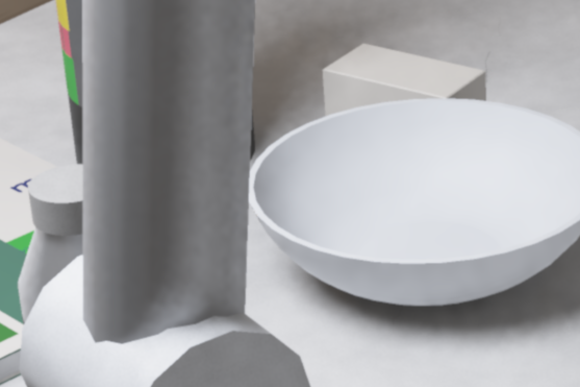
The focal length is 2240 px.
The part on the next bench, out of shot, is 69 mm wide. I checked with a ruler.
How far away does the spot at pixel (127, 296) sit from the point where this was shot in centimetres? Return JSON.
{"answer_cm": 68.9}
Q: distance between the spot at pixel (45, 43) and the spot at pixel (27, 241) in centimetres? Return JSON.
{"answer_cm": 25.4}
